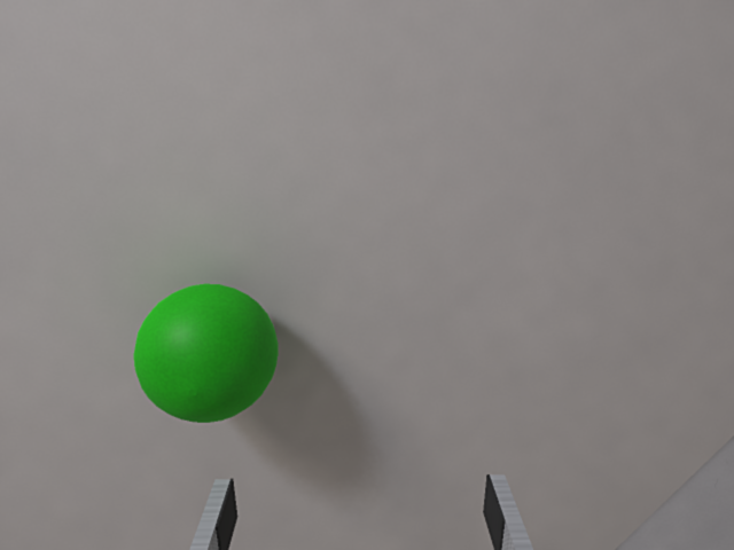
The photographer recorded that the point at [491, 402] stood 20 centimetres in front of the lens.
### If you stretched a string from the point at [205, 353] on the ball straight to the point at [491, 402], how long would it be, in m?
I get 0.117 metres.

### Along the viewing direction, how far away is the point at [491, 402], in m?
0.2 metres.

